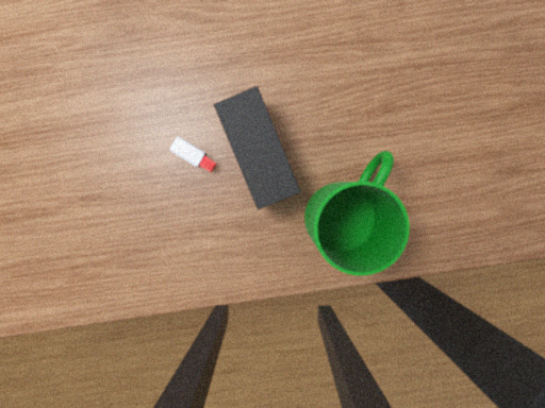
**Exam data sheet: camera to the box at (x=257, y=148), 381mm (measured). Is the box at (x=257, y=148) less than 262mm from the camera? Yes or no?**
No

